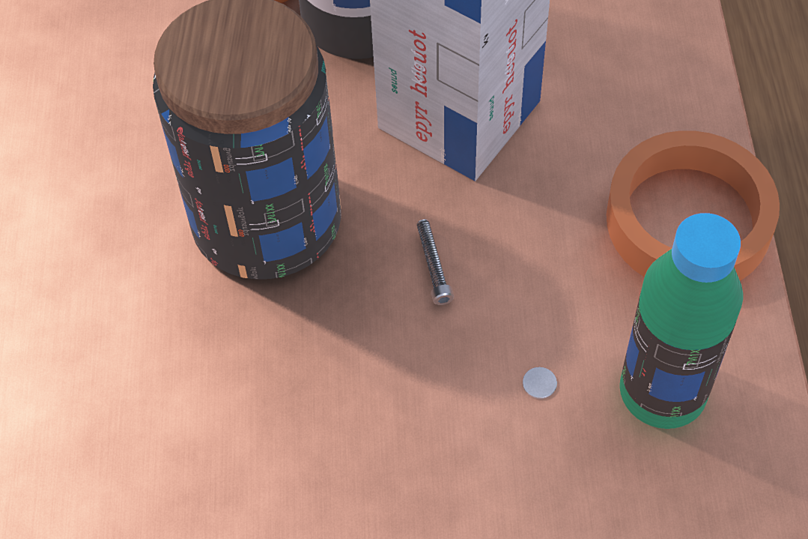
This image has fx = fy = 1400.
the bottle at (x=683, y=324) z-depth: 26.3 in
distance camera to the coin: 30.4 in
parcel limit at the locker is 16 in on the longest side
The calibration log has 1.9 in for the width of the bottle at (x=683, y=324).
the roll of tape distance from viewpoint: 33.7 in
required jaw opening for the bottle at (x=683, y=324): 1.9 in
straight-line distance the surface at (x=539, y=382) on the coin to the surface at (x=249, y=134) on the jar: 8.5 in
